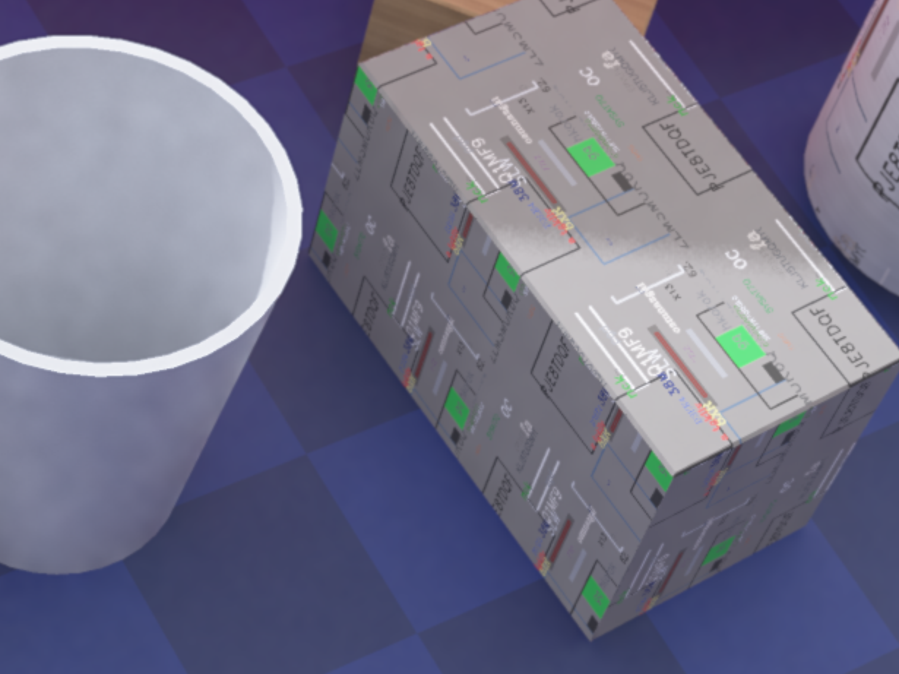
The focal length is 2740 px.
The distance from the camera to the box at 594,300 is 600 millimeters.
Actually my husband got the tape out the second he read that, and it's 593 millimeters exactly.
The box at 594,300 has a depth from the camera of 593 millimeters.
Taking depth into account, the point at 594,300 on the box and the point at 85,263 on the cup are 117 millimeters apart.
